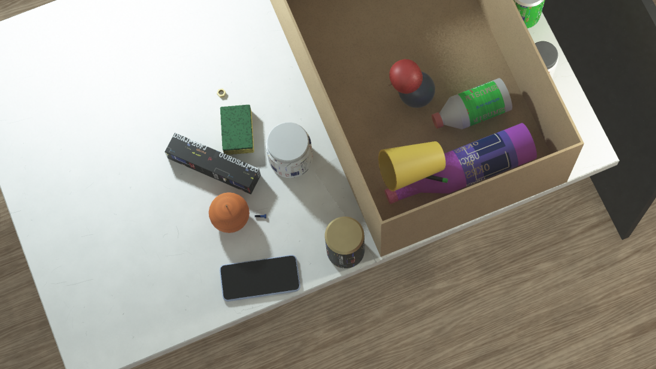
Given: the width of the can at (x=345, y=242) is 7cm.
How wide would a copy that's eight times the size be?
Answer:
56cm
